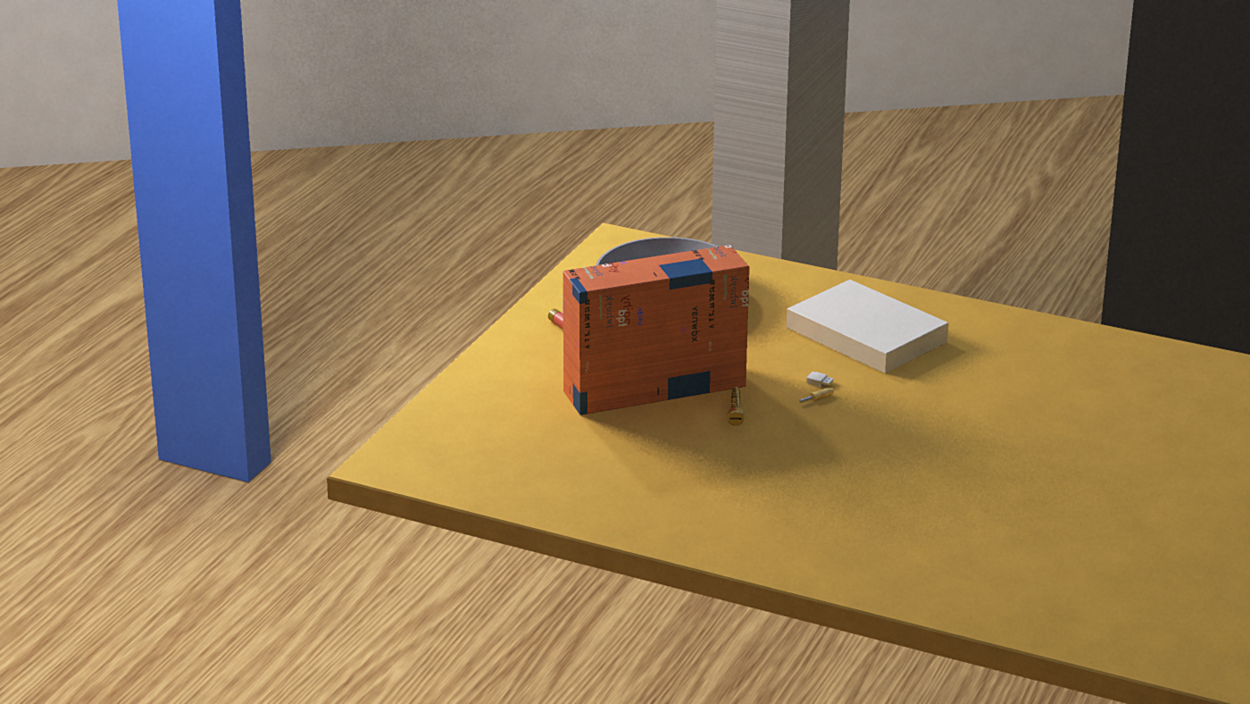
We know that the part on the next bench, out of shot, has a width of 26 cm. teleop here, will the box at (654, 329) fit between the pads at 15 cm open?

No.

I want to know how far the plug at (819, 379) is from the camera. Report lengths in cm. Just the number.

306

